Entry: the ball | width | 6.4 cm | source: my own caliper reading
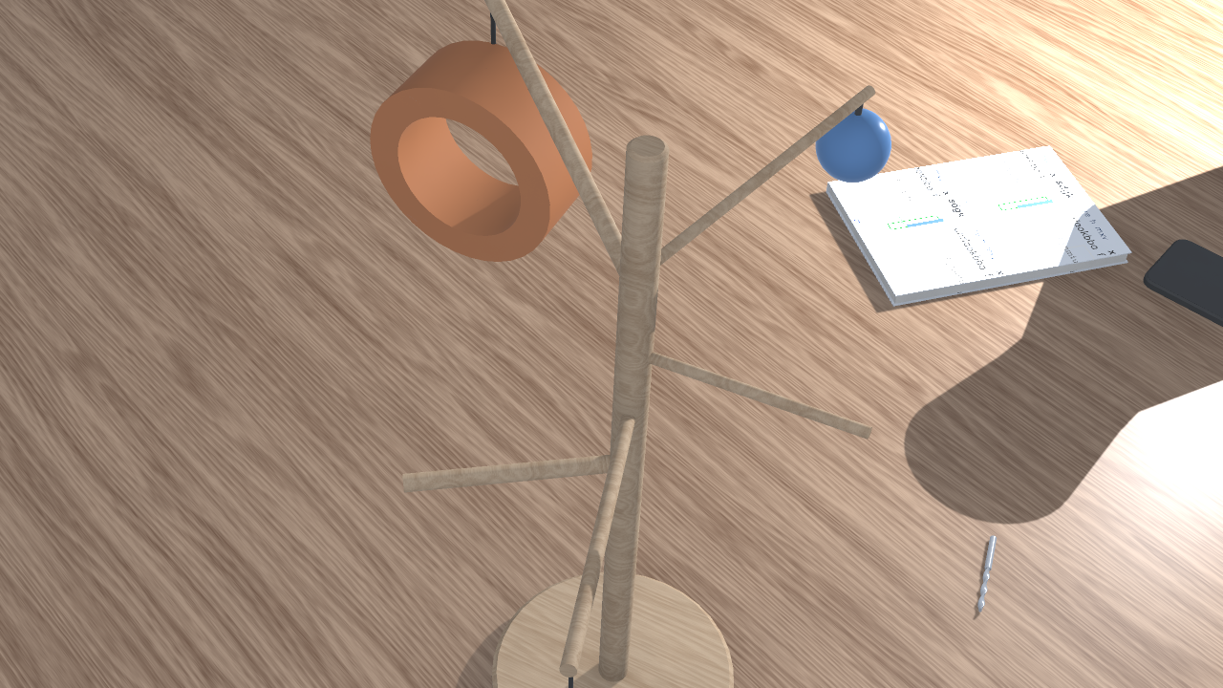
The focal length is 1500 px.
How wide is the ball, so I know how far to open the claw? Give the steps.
Physical span ~ 6.4 cm, as given
Answer: 6.4 cm
